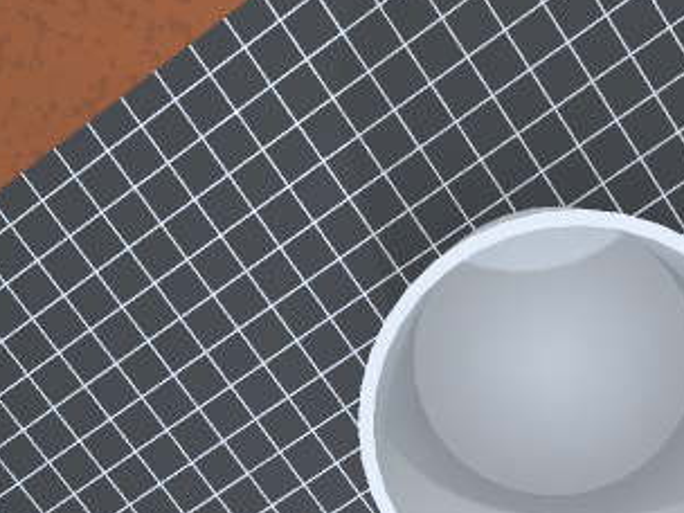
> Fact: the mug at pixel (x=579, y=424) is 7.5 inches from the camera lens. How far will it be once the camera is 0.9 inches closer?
6.6 inches
